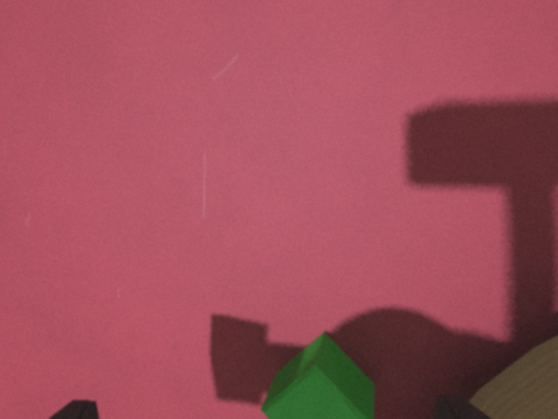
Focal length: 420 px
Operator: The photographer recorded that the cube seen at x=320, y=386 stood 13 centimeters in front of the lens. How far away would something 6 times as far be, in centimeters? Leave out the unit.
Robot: 78
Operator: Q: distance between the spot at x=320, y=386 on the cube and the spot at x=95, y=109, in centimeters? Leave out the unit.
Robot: 13.1
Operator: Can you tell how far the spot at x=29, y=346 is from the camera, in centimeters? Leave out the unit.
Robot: 18.8
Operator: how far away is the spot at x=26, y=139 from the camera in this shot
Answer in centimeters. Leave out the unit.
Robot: 17.2
